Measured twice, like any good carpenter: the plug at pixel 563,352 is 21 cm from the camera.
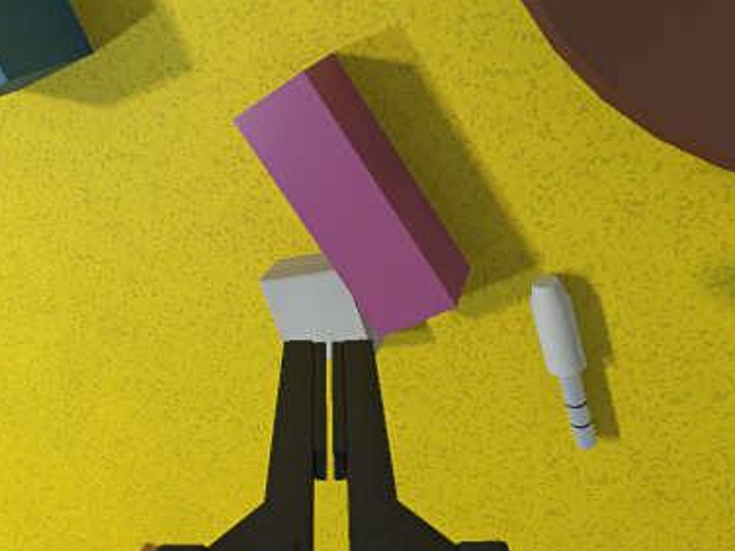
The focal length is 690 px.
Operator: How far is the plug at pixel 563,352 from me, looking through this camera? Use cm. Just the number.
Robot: 21
